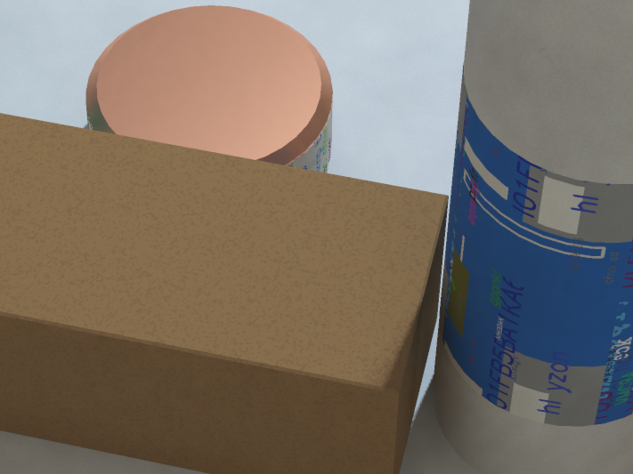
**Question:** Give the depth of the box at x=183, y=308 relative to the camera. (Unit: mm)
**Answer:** around 595 millimeters

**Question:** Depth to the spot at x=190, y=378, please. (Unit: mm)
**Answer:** around 596 millimeters

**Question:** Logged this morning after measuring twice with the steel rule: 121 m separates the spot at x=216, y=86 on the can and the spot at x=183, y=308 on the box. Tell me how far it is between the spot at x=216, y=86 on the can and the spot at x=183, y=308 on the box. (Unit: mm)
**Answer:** I think there's been a mix-up: it looks like 121 millimeters, not 121 m.

